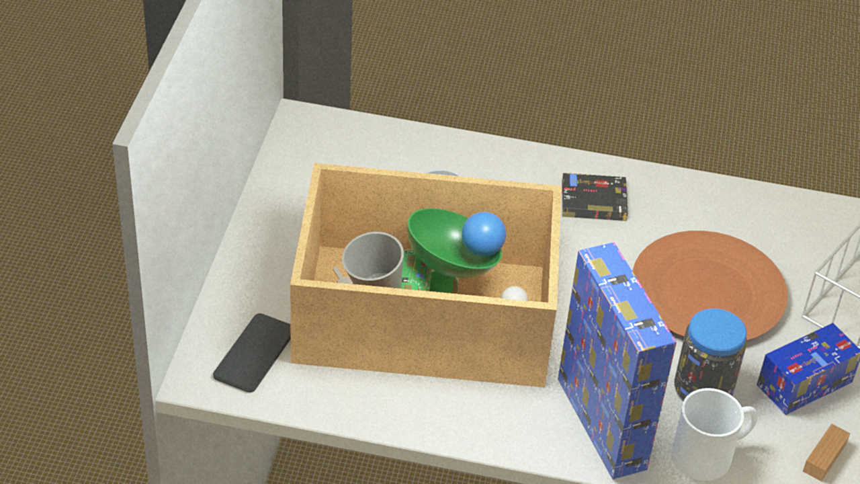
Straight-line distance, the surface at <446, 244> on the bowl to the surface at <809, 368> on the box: 57 centimetres.
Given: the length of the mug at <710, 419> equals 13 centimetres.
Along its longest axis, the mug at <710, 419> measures 13 centimetres.
